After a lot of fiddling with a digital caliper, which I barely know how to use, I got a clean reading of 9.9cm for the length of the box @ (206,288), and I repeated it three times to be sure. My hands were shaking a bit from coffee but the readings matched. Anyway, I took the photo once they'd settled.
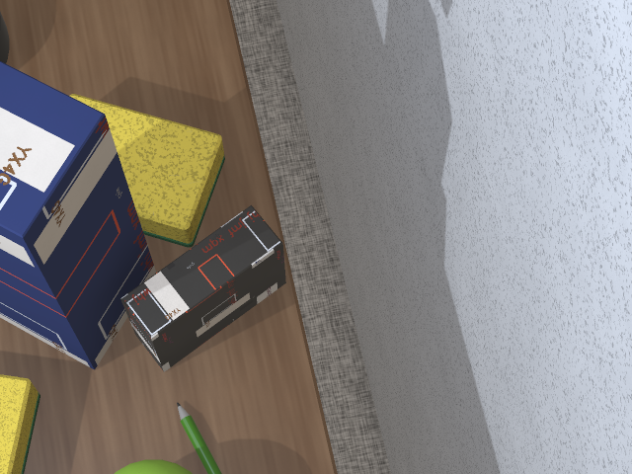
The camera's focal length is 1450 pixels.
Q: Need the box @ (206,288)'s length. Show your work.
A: Physical size ≈ 9.9 cm (given)
Answer: 9.9 cm
